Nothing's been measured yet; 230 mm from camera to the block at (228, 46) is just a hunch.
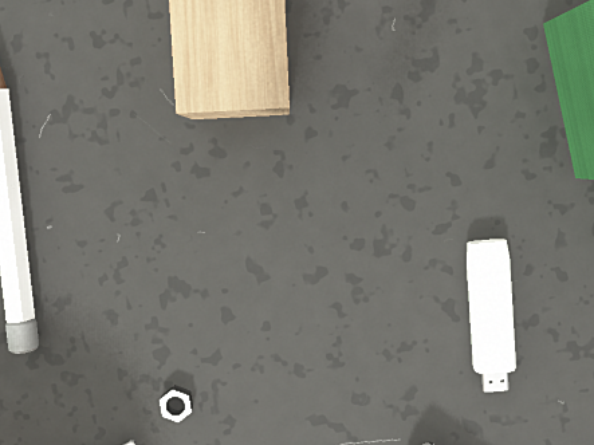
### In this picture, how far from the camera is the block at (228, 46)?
182 mm

